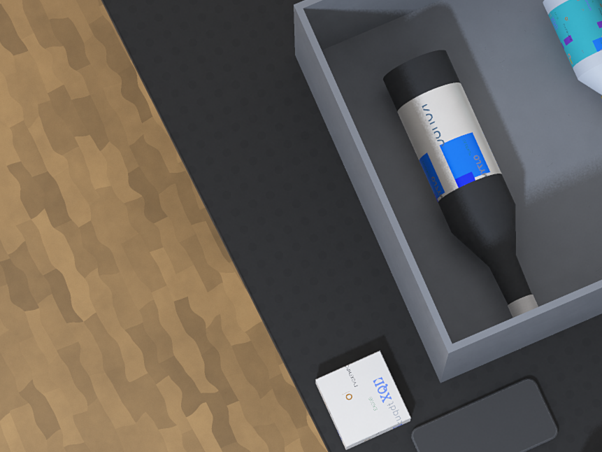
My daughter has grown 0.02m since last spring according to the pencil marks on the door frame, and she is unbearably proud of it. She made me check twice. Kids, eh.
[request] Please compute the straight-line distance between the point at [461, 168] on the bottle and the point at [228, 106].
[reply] approx. 0.28m
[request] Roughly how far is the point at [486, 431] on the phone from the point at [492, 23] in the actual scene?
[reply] approx. 0.46m
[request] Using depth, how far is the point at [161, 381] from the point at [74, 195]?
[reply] approx. 0.28m
